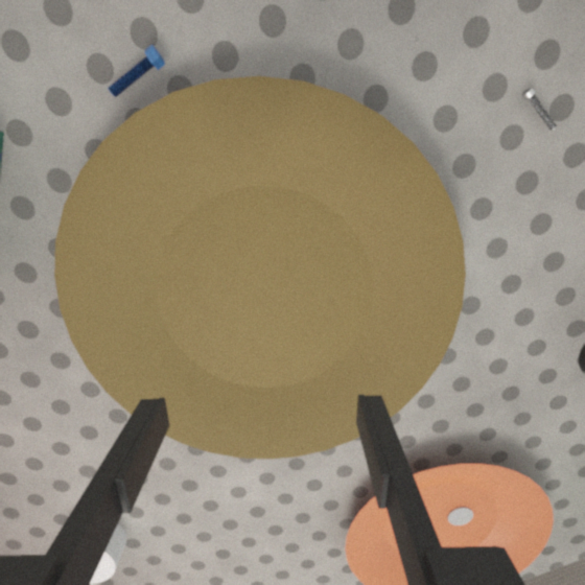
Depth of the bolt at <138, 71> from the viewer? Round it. 18 cm
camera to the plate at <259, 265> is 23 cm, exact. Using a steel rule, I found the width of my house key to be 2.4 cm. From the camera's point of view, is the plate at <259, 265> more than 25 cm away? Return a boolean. false
